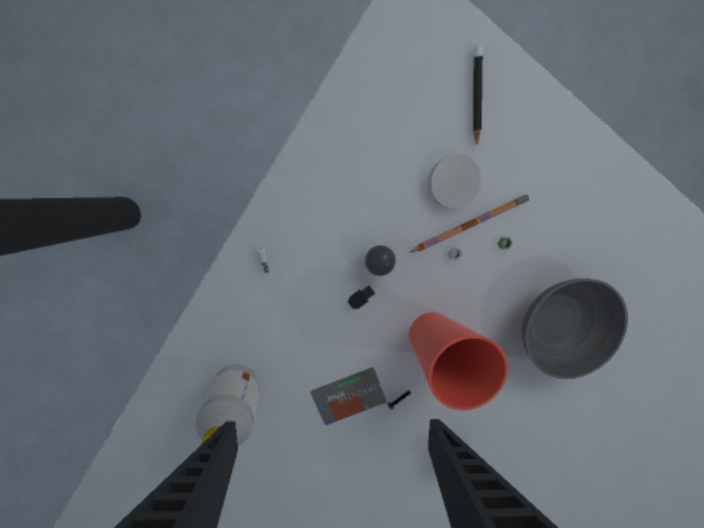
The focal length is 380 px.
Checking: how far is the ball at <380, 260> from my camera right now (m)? 0.411 m
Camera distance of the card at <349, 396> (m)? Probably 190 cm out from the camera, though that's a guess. 0.471 m
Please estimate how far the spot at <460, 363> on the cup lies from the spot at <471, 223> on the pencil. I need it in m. 0.16 m
